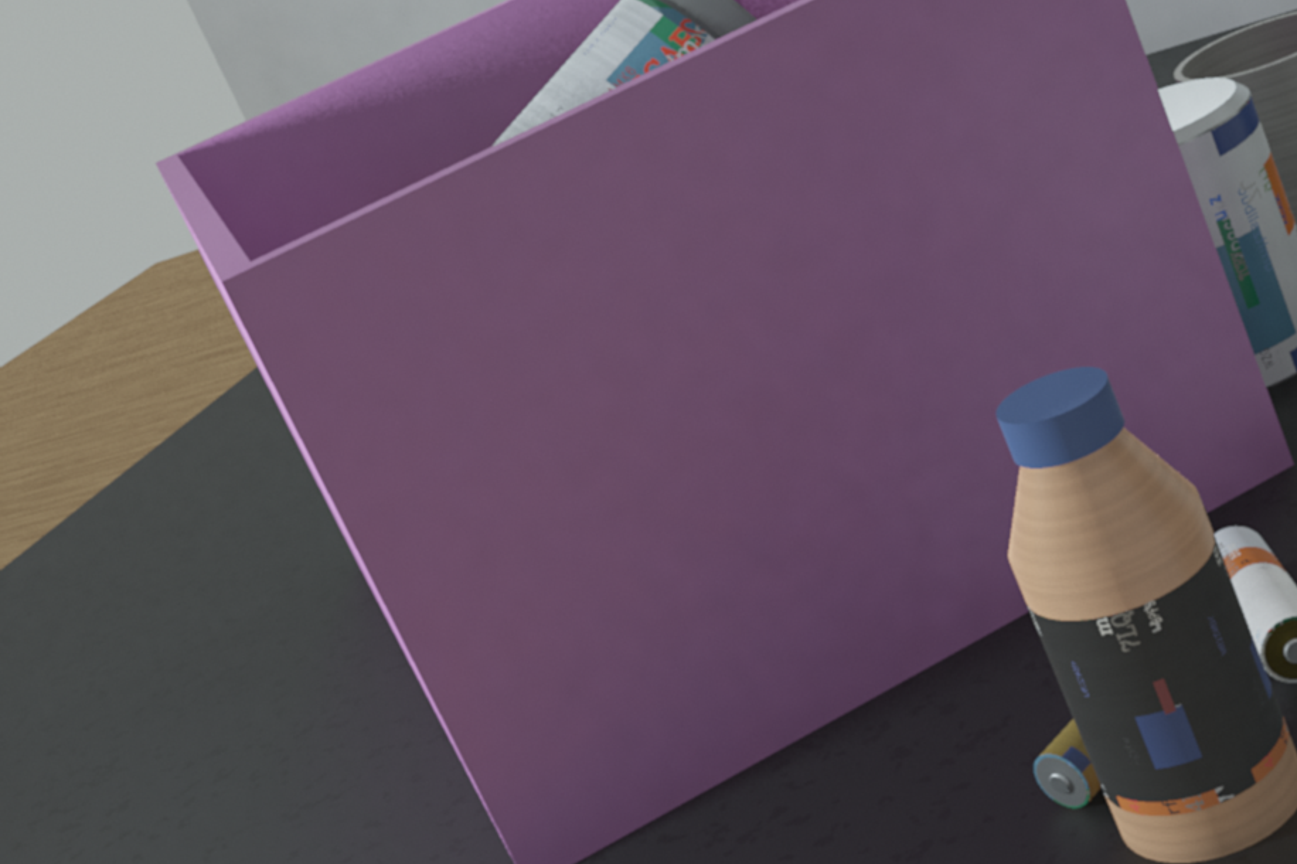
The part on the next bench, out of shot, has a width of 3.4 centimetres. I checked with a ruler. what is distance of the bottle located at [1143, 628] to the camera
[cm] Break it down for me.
Physical span ~ 5.0 cm
Edge pixels: (1047, 651), (1229, 578)
Span in the image = sqrt((1229 - 1047)**2 + (651 - 578)**2) = 196 px
Focal length ~ 2160 px
Distance from the camera = focal length * physical span / span in the image = 2160 * 5.0 / 196 = 55.1 cm
